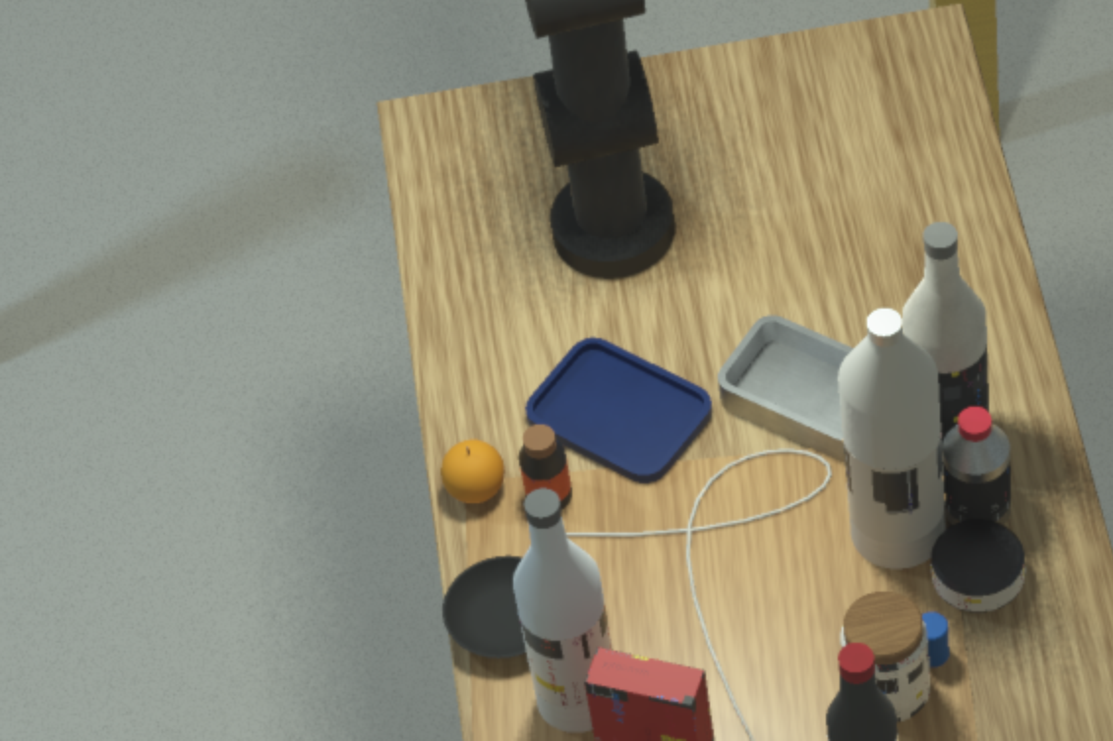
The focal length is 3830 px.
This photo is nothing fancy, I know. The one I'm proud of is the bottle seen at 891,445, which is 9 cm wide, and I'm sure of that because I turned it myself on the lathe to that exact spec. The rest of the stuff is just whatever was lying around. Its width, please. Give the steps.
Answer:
Physical span ~ 9.0 cm (given)
No estimate is needed, so the answer is 9.0 cm.
